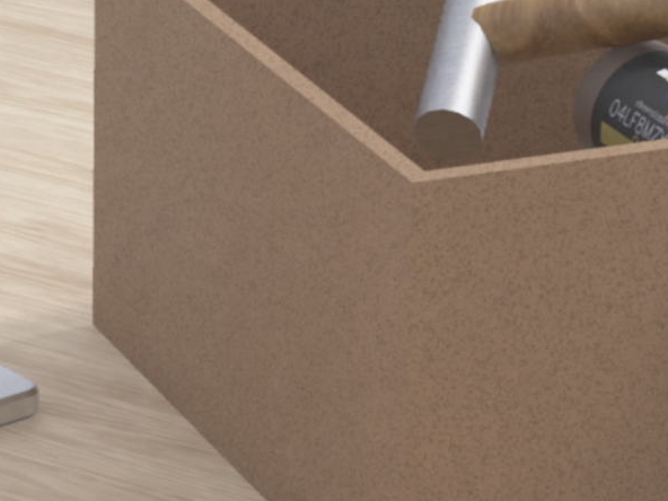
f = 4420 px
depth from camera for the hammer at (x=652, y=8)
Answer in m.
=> roughly 1.69 metres
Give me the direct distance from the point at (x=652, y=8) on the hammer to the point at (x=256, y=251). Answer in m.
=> roughly 0.19 metres
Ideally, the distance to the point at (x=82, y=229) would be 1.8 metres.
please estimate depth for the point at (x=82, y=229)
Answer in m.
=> roughly 1.91 metres
